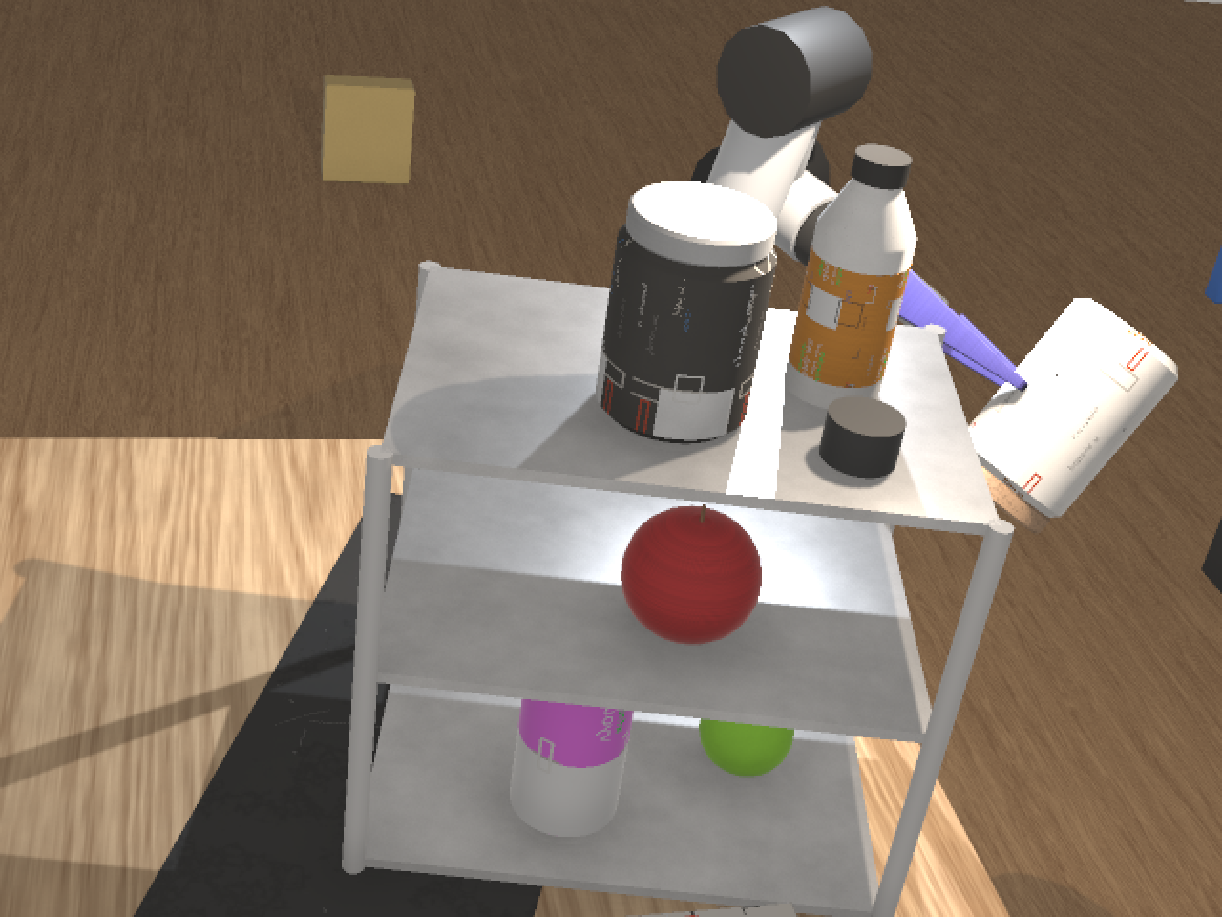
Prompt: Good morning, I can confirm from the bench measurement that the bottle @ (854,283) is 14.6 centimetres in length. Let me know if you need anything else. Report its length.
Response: 14.6 centimetres

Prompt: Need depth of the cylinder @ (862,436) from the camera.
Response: ~83.5 centimetres

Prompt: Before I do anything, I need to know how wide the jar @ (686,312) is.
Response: ~7.8 centimetres

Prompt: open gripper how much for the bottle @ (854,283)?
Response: ~5.3 centimetres

